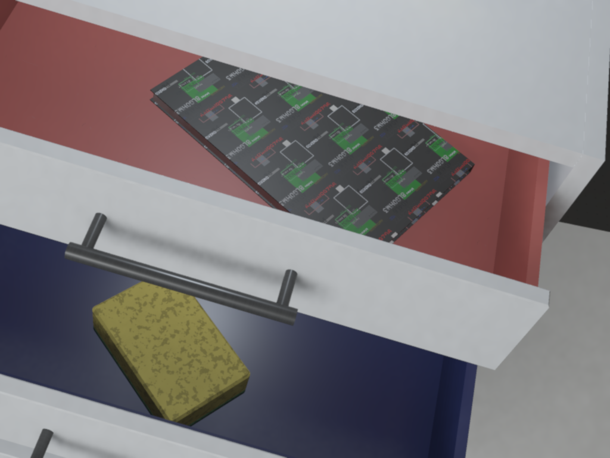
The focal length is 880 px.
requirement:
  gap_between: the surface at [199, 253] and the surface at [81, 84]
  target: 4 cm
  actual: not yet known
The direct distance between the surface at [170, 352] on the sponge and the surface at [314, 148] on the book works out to 19 cm.
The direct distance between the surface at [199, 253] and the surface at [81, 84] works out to 19 cm.
